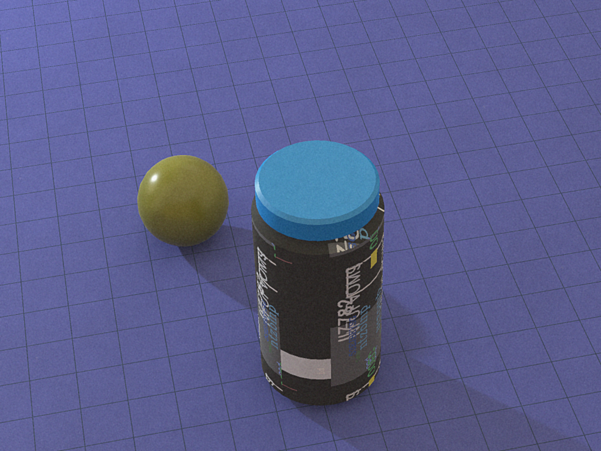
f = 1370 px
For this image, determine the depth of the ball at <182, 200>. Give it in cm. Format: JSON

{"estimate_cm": 82.2}

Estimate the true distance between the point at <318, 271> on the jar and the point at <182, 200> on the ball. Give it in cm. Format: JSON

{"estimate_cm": 16.3}

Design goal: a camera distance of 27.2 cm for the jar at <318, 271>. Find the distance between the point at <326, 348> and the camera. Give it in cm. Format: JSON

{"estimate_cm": 72.7}

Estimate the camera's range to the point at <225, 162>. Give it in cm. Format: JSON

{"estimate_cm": 91.8}

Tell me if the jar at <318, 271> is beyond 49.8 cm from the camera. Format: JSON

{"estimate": true}

